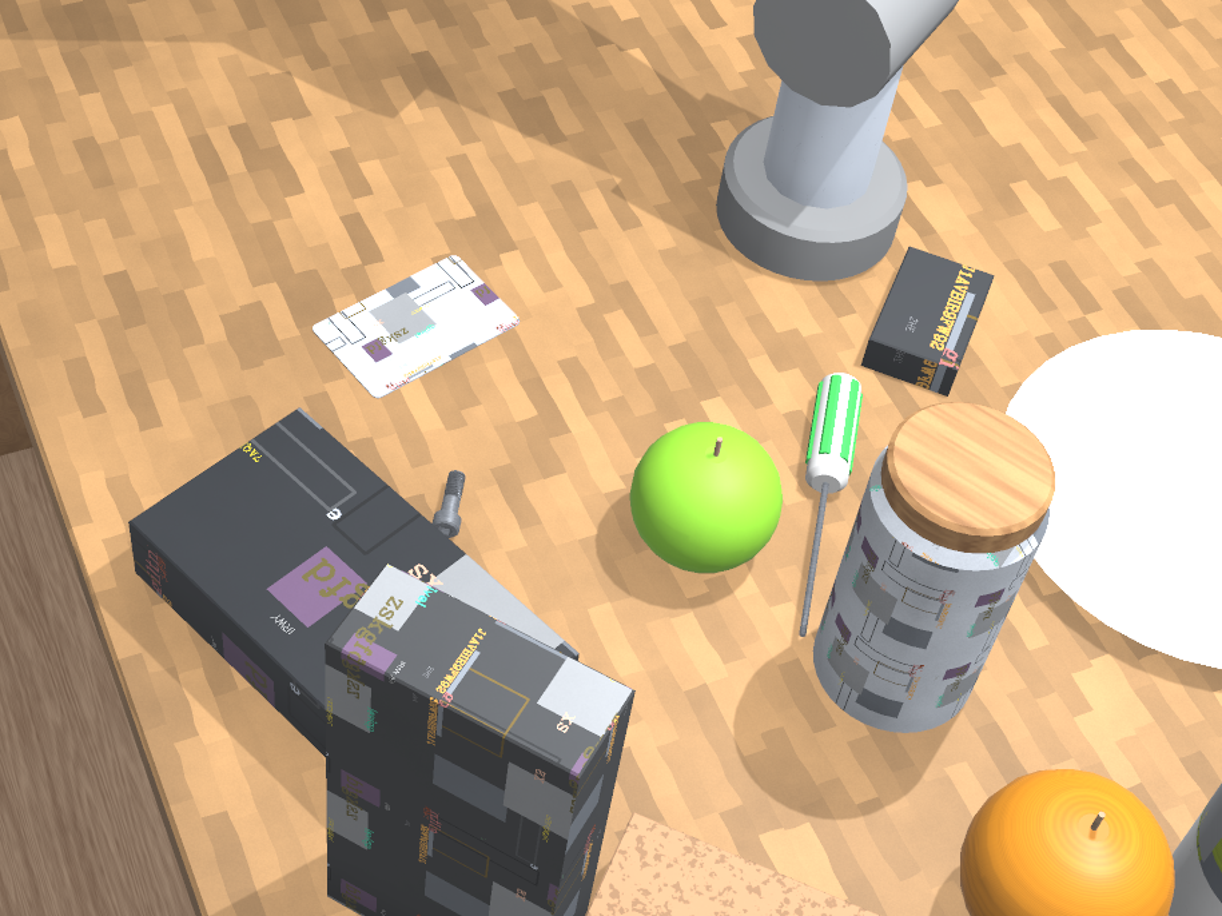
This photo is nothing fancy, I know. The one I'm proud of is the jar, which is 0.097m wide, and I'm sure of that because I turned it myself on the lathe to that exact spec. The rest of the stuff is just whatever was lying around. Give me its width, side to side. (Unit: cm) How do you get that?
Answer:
Actual span = 9.7 cm (from the question)
There's nothing to calculate: the width is 9.7 cm.
